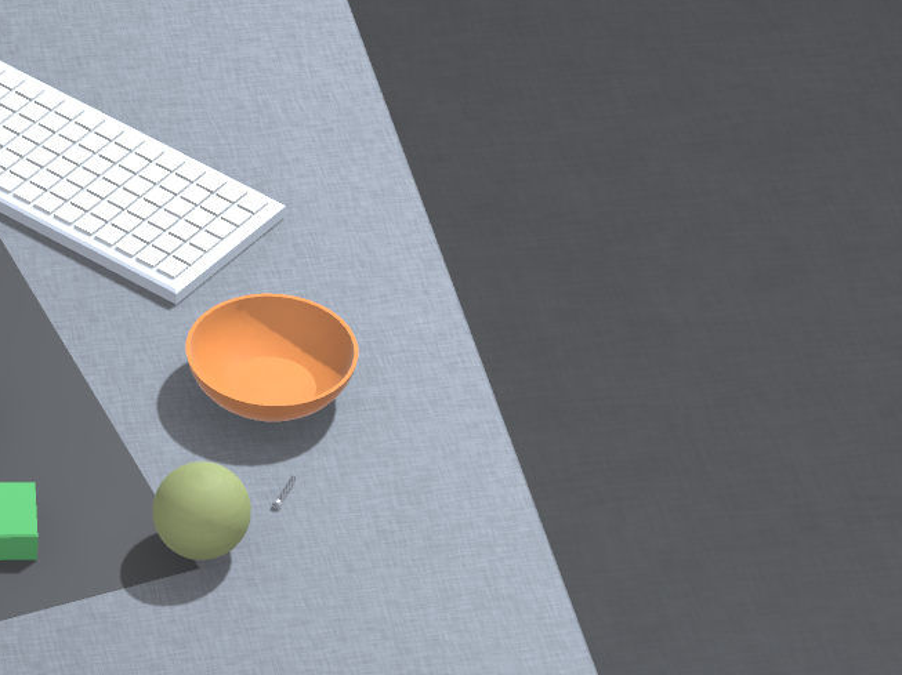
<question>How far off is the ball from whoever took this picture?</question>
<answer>3.53 meters.</answer>
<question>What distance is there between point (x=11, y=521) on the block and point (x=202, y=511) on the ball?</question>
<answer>0.13 meters.</answer>
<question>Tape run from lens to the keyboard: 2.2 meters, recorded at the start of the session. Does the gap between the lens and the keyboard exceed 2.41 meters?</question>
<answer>No.</answer>
